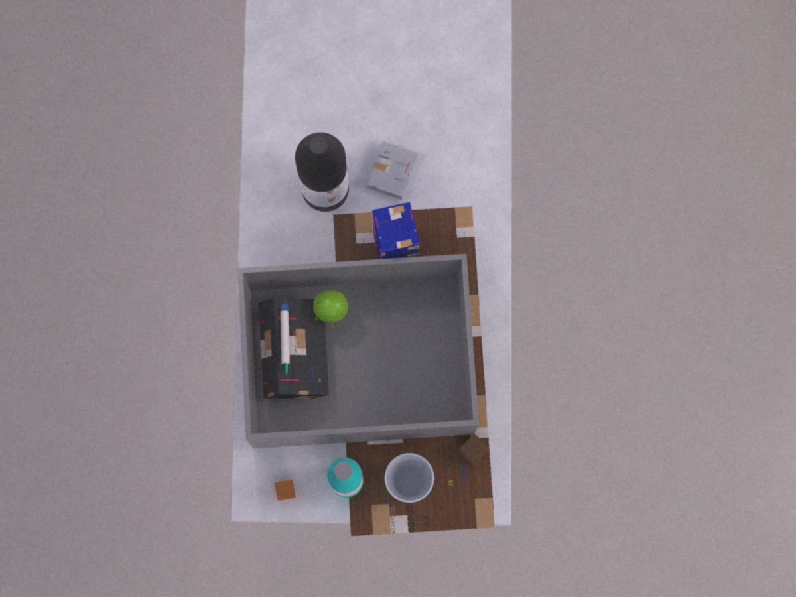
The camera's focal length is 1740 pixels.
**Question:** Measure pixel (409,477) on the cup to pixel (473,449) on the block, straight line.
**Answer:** 13 cm

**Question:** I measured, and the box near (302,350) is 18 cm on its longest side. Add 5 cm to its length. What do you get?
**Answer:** 23 cm

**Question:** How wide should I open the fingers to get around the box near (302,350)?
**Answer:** 12 cm

